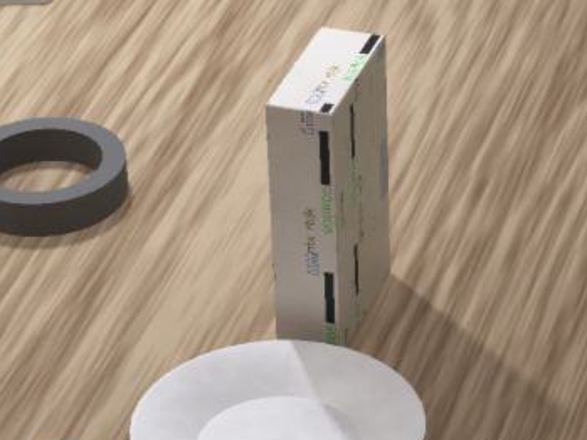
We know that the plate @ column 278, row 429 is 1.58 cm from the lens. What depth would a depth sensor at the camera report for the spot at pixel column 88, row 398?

Approximately 1.62 m.

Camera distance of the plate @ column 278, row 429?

Roughly 1.58 m. The 1.58 cm figure must have the wrong number or unit.

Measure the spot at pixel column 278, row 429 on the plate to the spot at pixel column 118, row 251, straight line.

Approximately 0.22 m.

